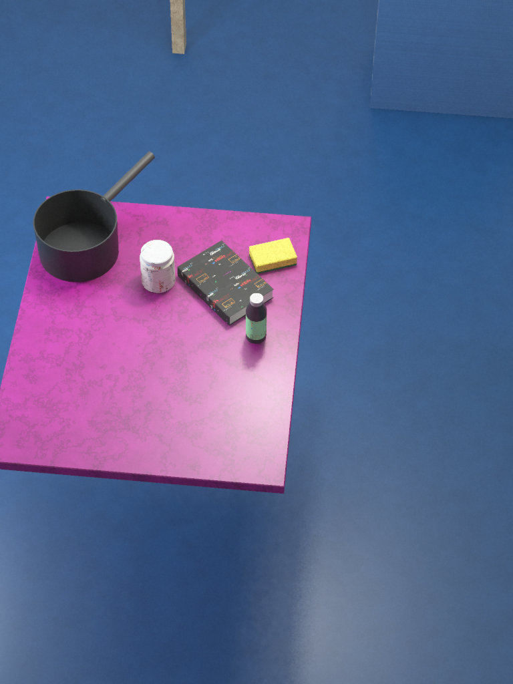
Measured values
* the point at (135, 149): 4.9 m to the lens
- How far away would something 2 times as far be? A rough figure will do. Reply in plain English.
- That comes to 9.8 m.
